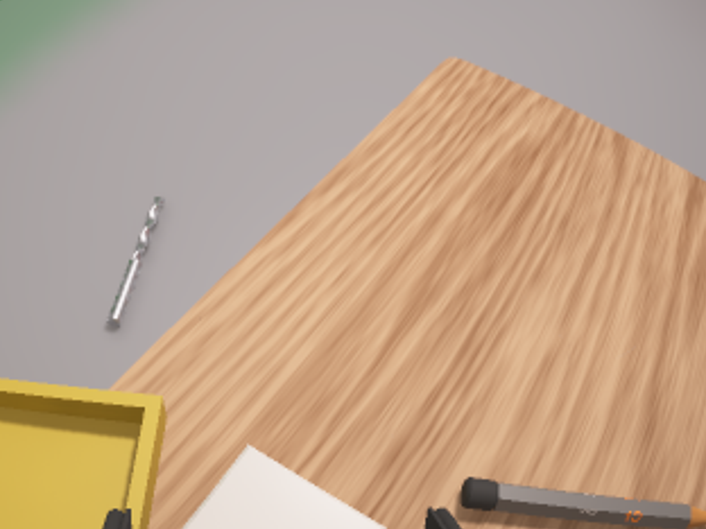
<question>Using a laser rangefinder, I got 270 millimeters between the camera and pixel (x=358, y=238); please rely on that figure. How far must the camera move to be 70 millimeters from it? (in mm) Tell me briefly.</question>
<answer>Going by the figure you gave, it's 200 millimeters.</answer>
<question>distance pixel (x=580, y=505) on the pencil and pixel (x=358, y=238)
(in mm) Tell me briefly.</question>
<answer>It comes to 138 millimeters.</answer>
